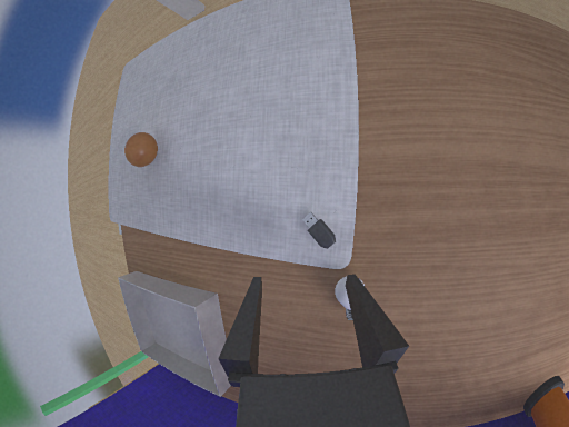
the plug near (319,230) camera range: 0.224 m.
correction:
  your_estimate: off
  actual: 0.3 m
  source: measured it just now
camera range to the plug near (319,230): 0.3 m.
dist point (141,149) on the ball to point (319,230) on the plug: 0.371 m.
